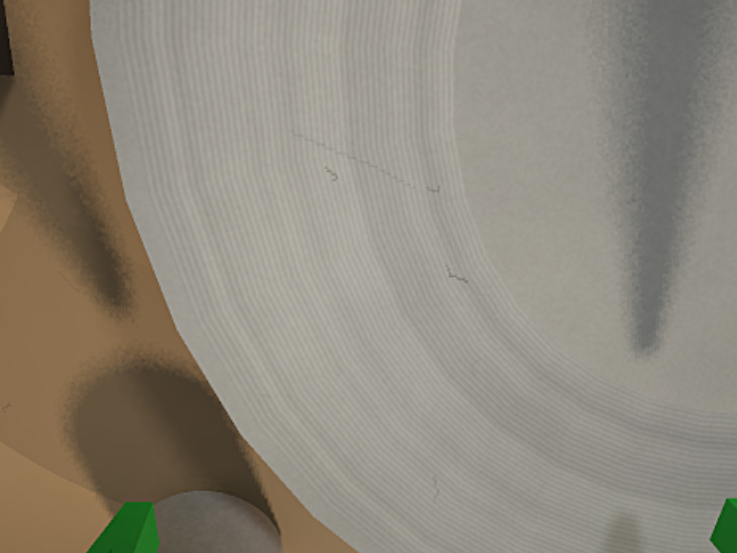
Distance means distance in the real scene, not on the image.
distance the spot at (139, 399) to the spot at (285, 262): 5 centimetres
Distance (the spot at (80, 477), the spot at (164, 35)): 9 centimetres
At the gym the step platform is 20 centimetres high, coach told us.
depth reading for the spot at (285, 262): 8 centimetres
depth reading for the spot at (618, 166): 9 centimetres
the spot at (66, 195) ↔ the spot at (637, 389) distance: 11 centimetres
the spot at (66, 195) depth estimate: 8 centimetres
